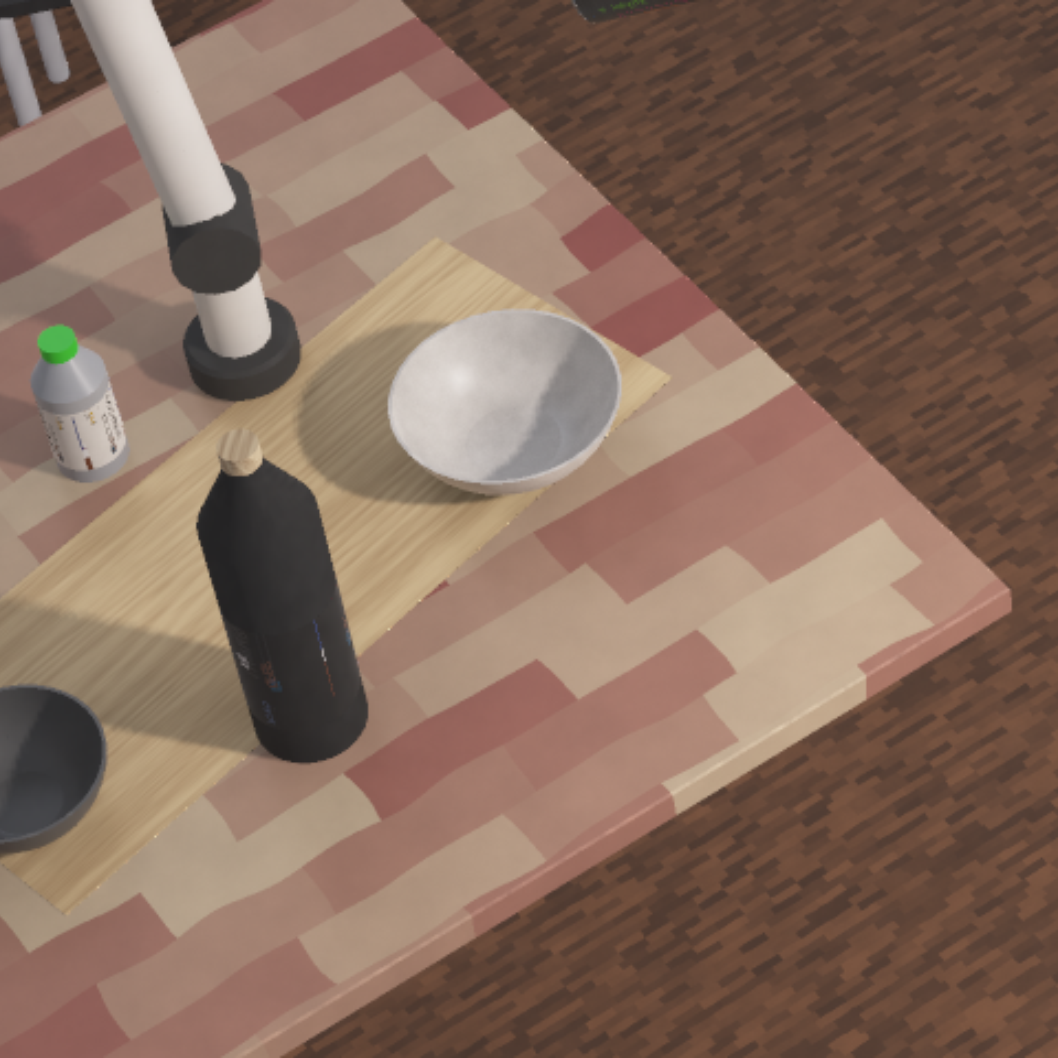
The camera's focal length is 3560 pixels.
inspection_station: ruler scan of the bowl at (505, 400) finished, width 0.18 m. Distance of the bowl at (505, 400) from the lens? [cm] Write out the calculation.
Actual size ≈ 18.0 cm (your figure)
Edge pixels: (389, 402), (618, 402)
Size in pixels = 618 − 389 = 229 px
Depth = focal length × actual size / size in pixels = 3560 × 18.0 / 229 = 279.8 cm
